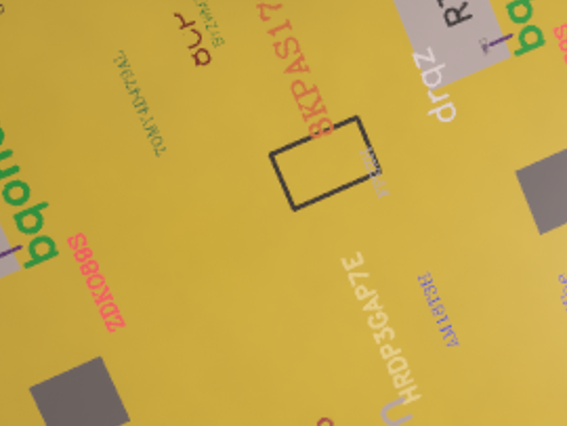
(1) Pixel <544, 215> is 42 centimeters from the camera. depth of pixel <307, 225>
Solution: ~40.6 centimeters
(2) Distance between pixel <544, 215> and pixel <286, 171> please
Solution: ~15.1 centimeters
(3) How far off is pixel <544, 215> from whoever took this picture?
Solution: 42 centimeters
